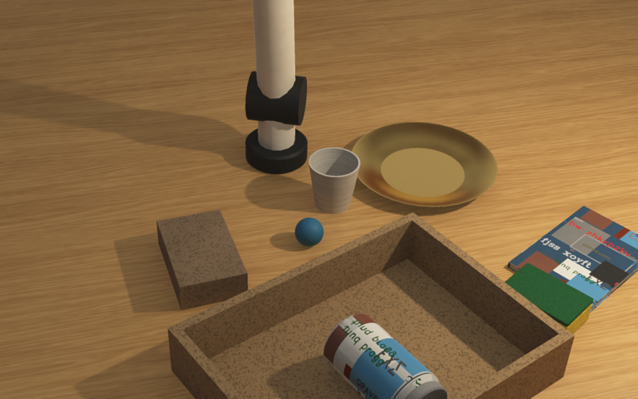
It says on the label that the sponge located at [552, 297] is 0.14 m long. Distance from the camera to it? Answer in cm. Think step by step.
Actual span ≈ 14.0 cm (given)
Opposite edges: (520, 268), (587, 319)
Span in pixels = √((587 - 520)² + (319 - 268)²) = 84 px
Focal length ≈ 950 px
Distance from the camera = focal length · actual span / span in pixels = 950 · 14.0 / 84 = 158.3 cm
